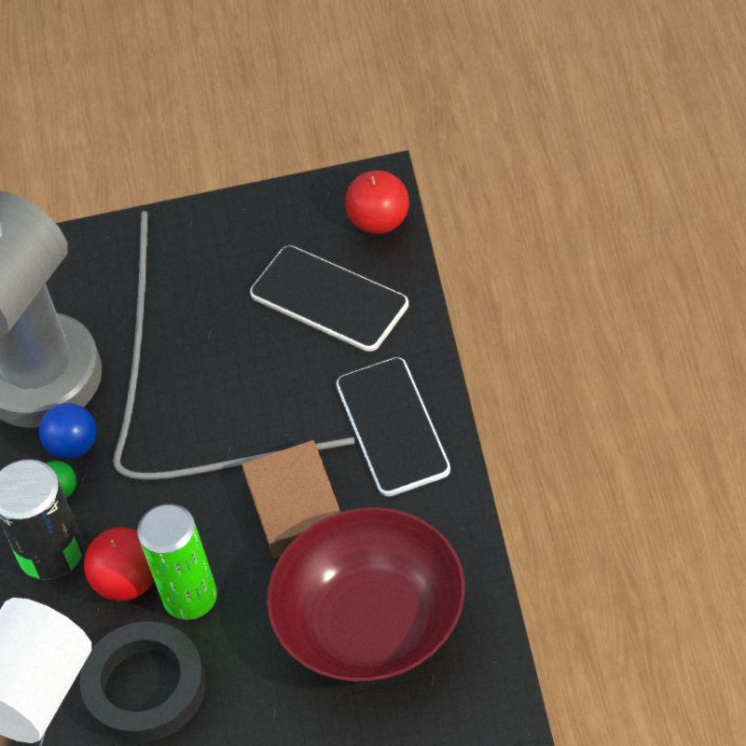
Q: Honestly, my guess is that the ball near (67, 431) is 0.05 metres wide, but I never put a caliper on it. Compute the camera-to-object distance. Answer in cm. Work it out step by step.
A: True size ≈ 5.5 cm
Endpoints: (39, 431), (95, 431)
Size in pixels = 95 − 39 = 56 px
Focal length ≈ 2390 px
Distance from the camera = focal length × true size ÷ size in pixels = 2390 × 5.5 ÷ 56 = 234.7 cm
